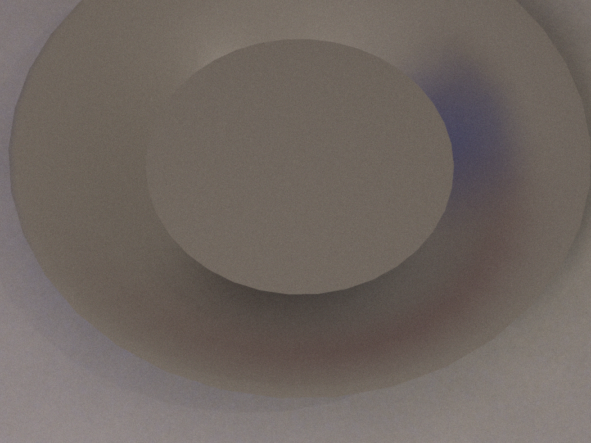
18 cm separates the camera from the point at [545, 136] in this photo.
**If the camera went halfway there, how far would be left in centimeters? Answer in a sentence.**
It works out to 9 centimetres.

